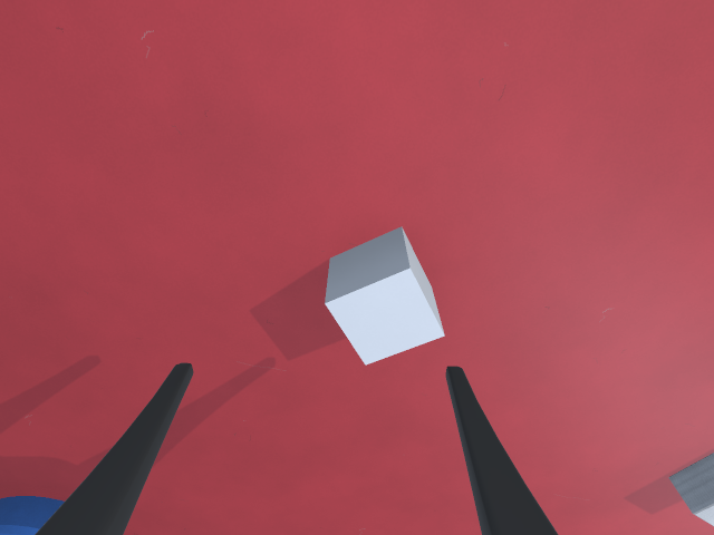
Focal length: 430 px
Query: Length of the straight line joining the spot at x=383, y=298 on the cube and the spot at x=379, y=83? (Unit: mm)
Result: 70 millimeters
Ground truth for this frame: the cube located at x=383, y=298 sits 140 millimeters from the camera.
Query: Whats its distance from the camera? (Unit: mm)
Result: 140 millimeters
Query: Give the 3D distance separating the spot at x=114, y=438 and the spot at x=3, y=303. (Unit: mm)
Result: 89 millimeters
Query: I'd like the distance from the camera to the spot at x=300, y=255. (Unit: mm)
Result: 167 millimeters
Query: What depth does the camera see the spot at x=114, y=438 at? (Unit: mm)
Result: 223 millimeters
